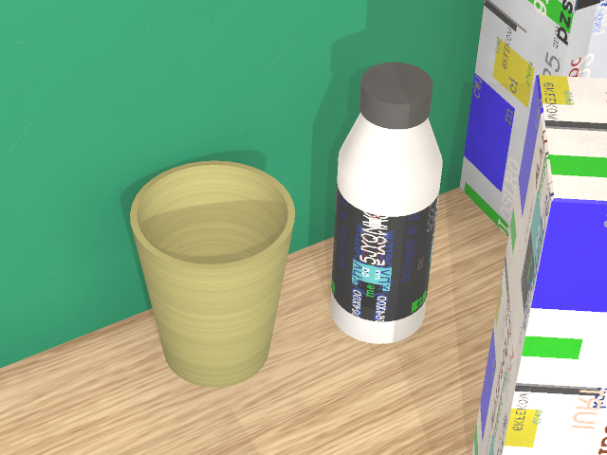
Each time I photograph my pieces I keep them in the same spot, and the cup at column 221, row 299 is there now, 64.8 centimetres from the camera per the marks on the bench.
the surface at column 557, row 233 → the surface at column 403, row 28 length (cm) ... 27.3
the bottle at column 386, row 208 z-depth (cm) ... 66.5
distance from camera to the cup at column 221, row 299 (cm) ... 64.8
